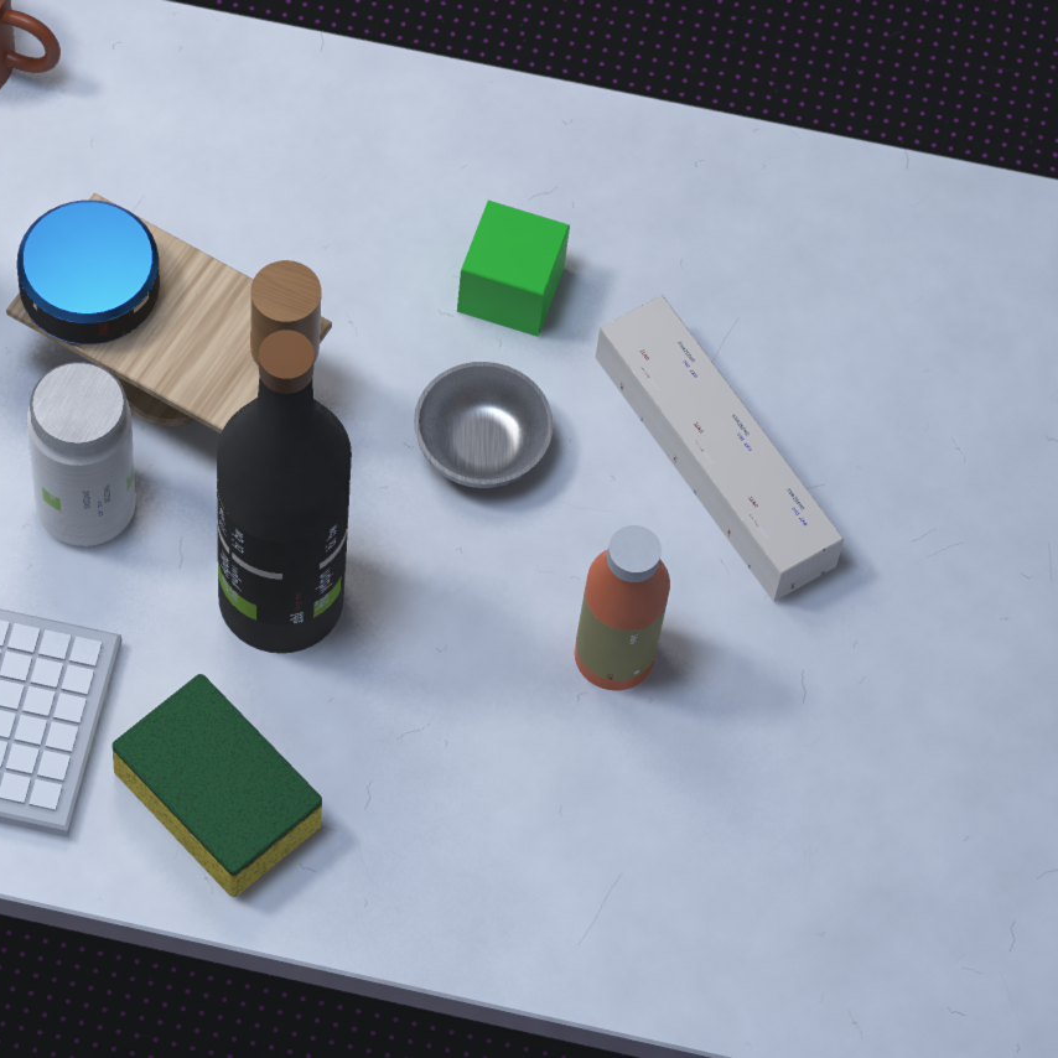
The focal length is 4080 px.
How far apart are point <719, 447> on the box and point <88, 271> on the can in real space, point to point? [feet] 1.3
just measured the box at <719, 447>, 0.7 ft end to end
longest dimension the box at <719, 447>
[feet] 0.7
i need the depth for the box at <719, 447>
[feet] 8.6
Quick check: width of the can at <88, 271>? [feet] 0.3
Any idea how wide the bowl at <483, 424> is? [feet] 0.3
